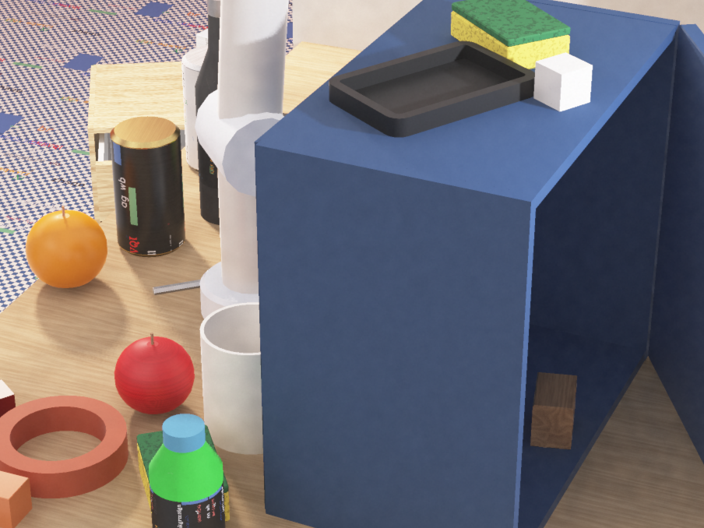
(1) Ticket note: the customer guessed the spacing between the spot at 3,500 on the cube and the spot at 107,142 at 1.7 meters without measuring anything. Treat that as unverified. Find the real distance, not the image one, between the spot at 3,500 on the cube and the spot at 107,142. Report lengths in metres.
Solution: About 1.67 m.
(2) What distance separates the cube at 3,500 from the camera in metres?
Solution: About 1.36 m.
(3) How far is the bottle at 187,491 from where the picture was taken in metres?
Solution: About 1.29 m.
